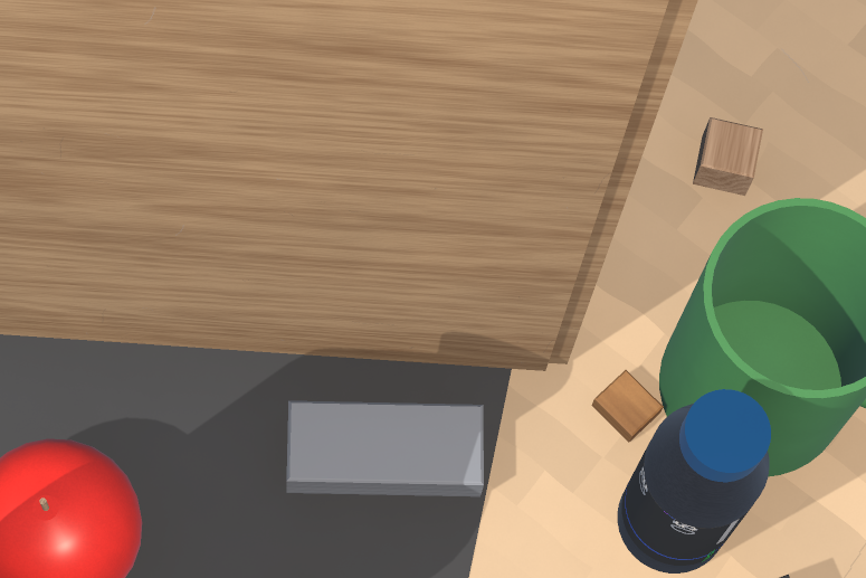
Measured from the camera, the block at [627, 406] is 0.95 meters away.
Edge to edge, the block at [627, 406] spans 0.021 meters.
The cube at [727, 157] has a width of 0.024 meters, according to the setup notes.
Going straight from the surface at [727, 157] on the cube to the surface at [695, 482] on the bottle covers 0.192 meters.
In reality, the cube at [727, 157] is 0.024 meters wide.
